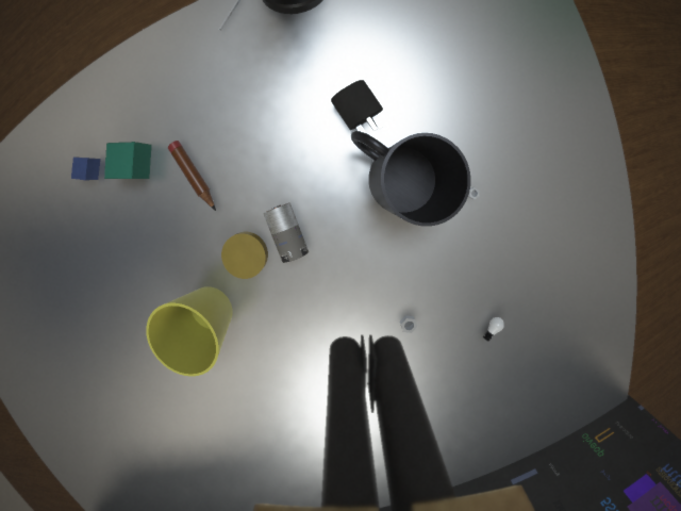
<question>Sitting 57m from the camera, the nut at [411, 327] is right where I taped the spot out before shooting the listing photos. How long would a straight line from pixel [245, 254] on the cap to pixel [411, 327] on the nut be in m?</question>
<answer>around 0.225m</answer>
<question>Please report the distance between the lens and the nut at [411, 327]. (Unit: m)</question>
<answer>57m can't be right. It looks like about 0.42m.</answer>
